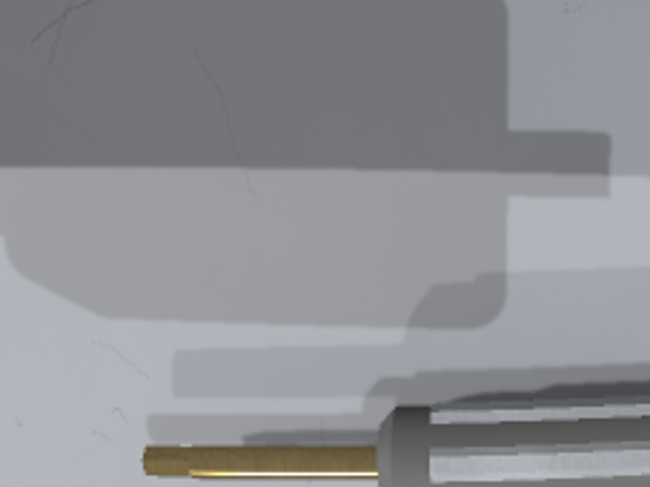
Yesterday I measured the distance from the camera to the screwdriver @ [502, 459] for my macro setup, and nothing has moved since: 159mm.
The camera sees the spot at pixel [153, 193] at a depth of 184mm.
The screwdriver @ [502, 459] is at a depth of 159mm.
